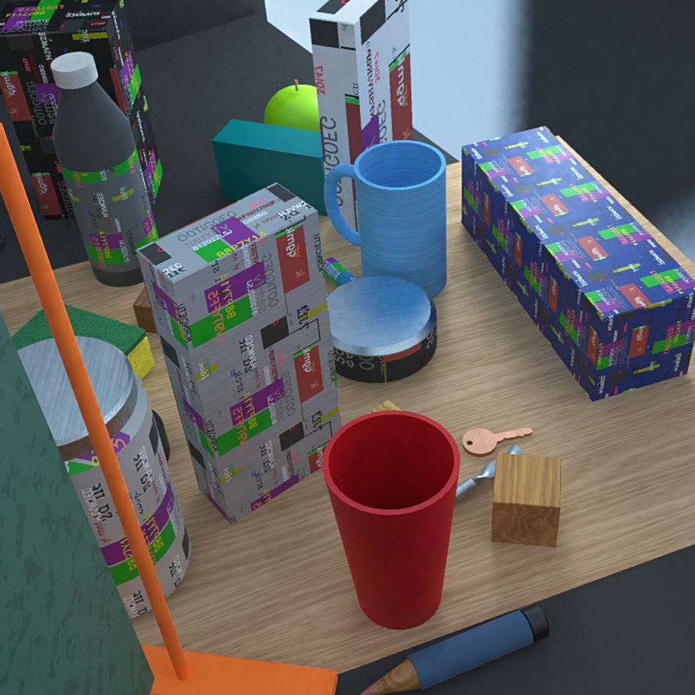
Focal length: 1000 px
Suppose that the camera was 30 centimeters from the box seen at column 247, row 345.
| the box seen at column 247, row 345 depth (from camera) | 30 centimeters. |
